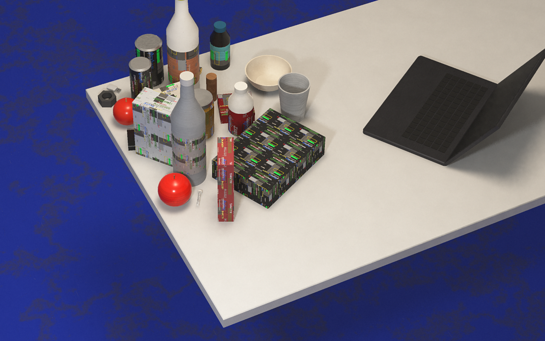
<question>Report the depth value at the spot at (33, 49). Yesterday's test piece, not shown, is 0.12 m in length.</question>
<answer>4.32 m</answer>
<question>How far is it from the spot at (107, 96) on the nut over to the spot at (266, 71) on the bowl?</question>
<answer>0.4 m</answer>
